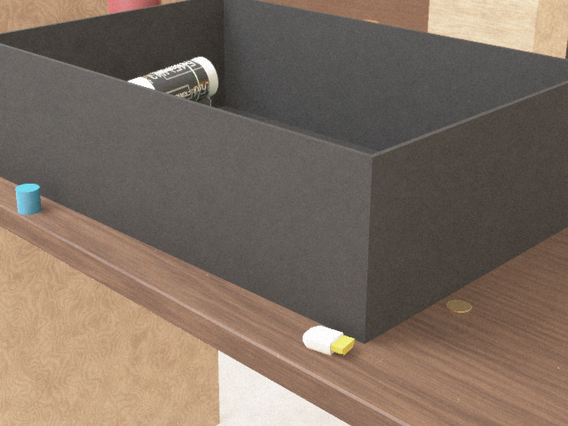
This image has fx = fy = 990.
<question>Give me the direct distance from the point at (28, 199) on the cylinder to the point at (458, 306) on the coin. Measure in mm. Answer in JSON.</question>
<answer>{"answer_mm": 495}</answer>
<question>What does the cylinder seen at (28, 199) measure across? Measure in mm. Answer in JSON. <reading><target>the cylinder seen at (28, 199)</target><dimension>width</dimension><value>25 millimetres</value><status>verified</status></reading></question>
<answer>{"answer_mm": 25}</answer>
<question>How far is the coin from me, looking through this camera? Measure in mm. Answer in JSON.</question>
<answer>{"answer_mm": 907}</answer>
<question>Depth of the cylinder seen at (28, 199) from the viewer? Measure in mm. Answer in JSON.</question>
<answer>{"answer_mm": 1098}</answer>
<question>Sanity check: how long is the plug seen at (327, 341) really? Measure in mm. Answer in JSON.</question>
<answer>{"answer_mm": 41}</answer>
